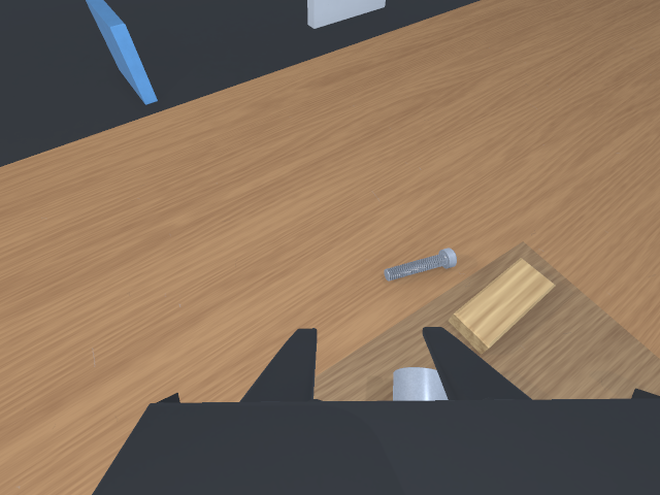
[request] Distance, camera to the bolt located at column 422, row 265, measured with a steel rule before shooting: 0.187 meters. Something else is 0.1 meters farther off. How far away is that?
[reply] That would be 0.287 meters.
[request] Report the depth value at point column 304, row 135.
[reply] 0.261 meters from the camera.
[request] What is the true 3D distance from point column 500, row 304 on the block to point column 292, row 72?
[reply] It comes to 0.265 meters.
